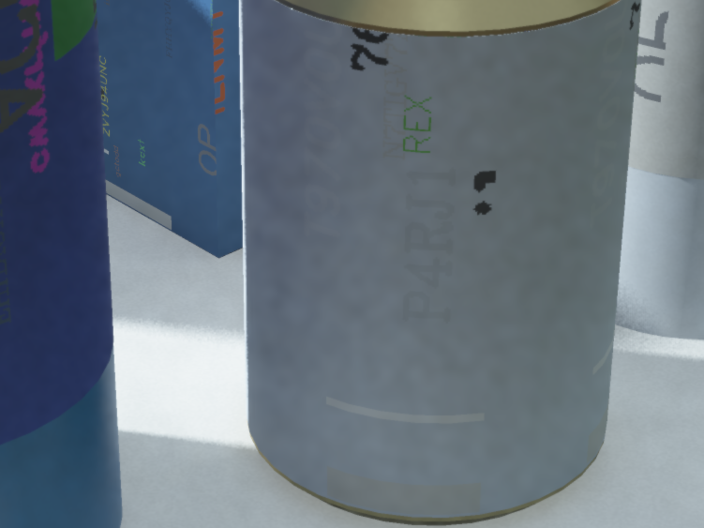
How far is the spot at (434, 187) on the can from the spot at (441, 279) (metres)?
0.019 meters

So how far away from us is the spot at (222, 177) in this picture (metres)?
0.494 meters

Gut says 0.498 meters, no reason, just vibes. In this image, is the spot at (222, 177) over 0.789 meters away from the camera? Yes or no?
No

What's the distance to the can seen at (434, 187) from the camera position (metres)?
0.374 meters

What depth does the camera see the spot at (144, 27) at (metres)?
0.493 meters

